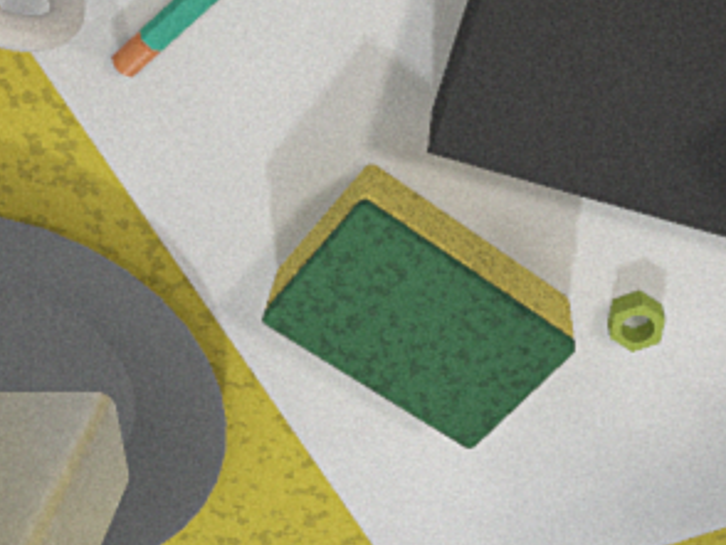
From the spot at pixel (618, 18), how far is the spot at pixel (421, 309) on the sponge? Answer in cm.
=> I'd say 12.2 centimeters.
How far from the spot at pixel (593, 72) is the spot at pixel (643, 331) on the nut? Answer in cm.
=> About 12.5 centimeters apart.
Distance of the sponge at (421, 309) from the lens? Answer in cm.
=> 36.7 centimeters, roughly.
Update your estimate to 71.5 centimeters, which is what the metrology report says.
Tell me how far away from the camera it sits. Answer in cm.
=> It's 71.5 centimeters away.
